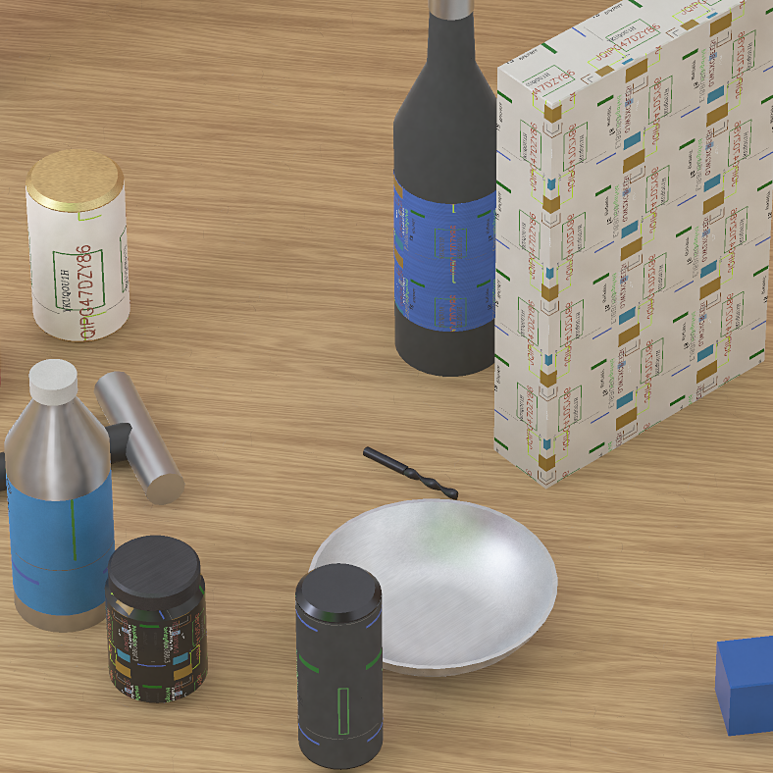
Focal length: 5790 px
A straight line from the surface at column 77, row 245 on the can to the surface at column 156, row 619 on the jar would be 36cm long.
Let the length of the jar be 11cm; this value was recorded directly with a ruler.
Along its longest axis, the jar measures 11cm.
